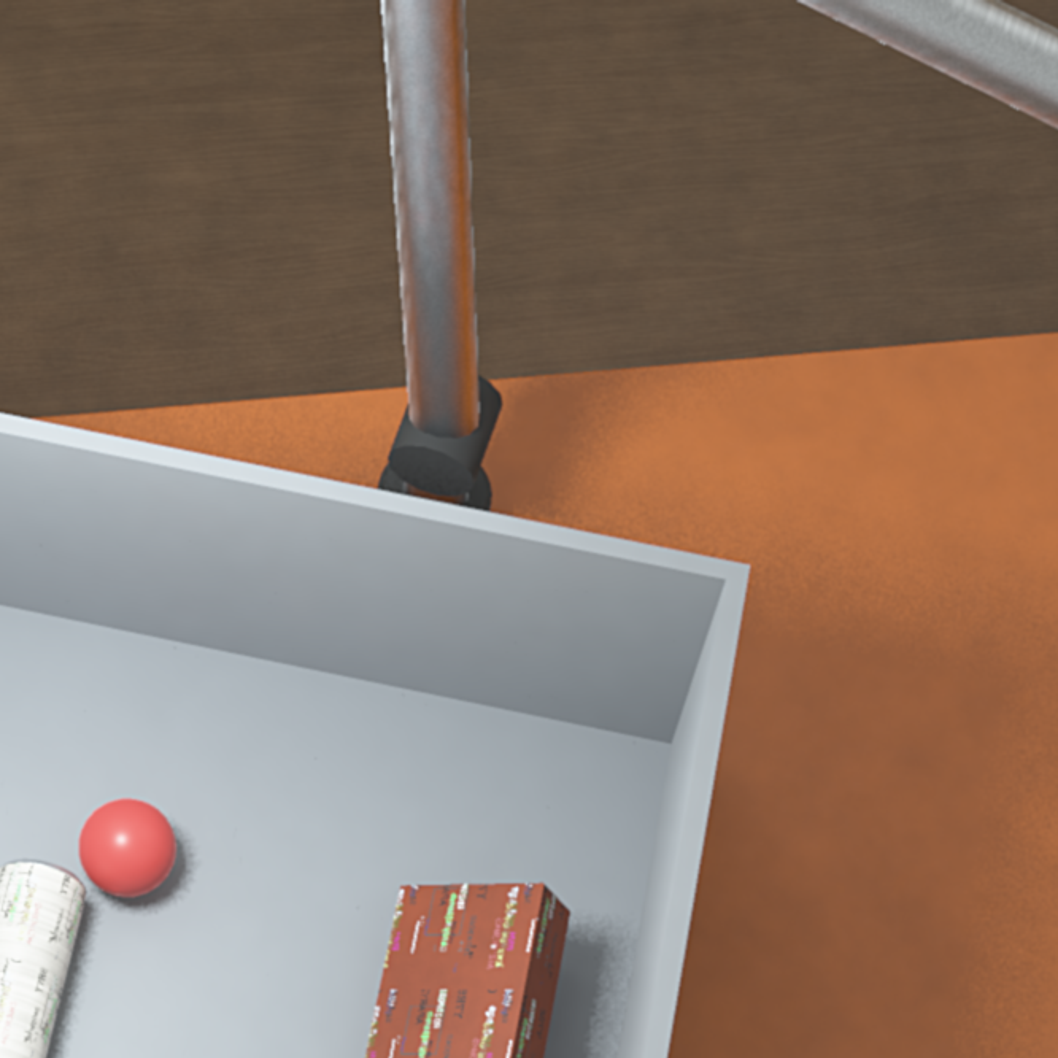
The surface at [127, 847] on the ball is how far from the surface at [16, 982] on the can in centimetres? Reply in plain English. It comes to 10 cm.
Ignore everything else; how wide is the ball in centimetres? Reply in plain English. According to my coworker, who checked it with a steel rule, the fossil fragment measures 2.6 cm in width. It measures about 6 cm.
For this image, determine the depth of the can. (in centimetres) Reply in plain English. Close to 210 cm.
